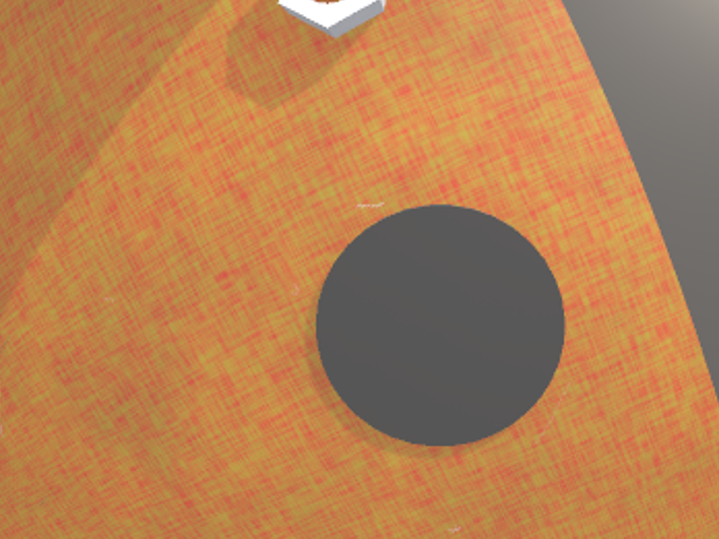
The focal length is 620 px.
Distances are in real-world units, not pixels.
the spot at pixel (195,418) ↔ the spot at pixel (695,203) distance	0.202 meters
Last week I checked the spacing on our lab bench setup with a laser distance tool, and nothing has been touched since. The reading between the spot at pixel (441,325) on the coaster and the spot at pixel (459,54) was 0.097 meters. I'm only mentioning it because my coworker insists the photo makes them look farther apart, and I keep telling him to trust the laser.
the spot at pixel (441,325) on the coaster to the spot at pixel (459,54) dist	0.097 meters
